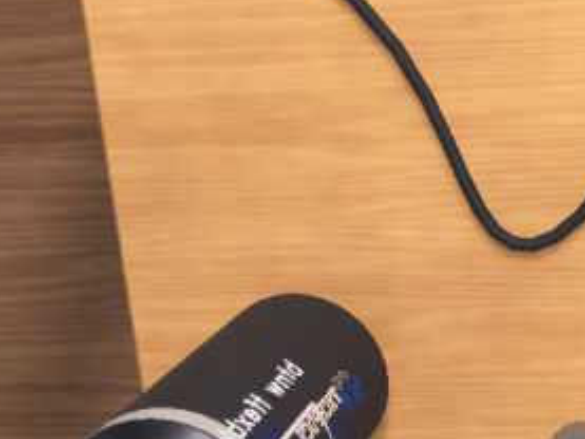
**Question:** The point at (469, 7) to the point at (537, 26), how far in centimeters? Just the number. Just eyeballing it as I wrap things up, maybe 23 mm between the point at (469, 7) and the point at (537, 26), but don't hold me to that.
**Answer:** 2.4

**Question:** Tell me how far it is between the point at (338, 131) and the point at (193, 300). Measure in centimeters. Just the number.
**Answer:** 8.7

